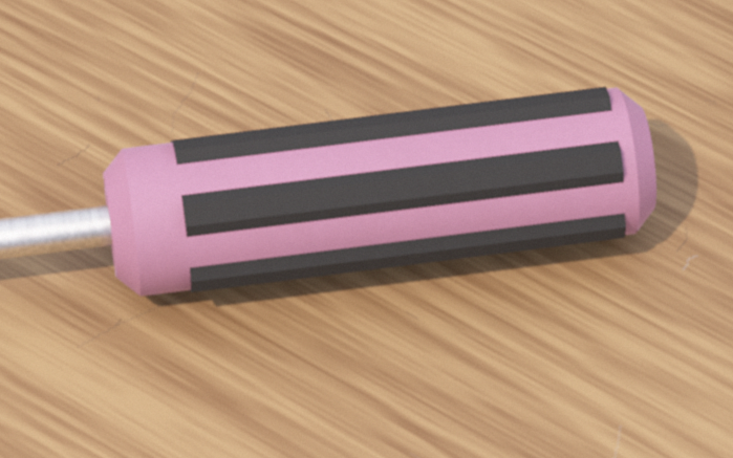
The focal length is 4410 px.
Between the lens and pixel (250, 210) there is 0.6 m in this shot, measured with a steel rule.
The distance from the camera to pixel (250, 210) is 0.6 m.
